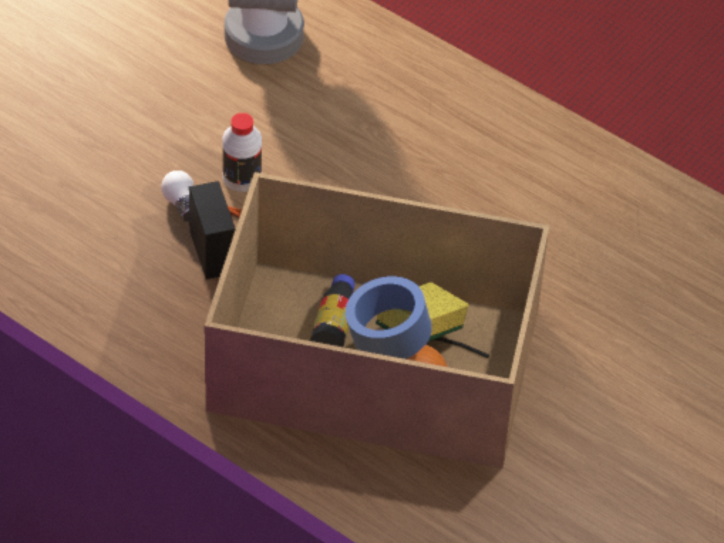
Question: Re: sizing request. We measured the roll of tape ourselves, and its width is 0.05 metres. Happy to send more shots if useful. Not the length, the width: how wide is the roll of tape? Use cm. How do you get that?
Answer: Real span ≈ 5.0 cm (from the question)
There's nothing to calculate: the width is 5.0 cm.
